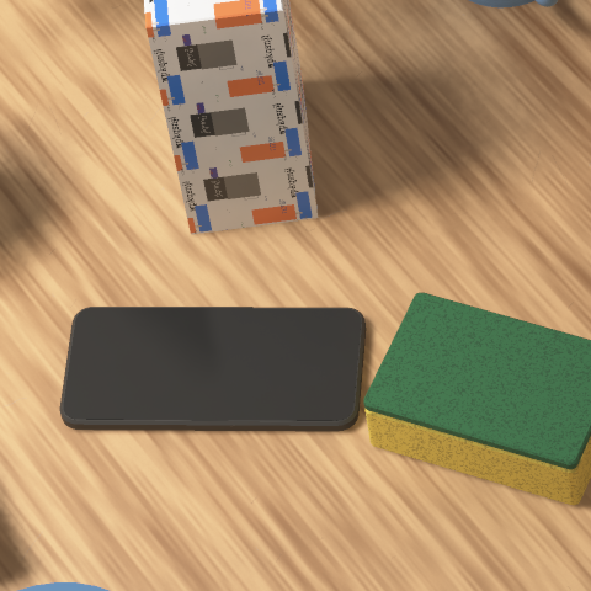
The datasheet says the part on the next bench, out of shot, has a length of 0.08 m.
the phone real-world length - 0.15 m
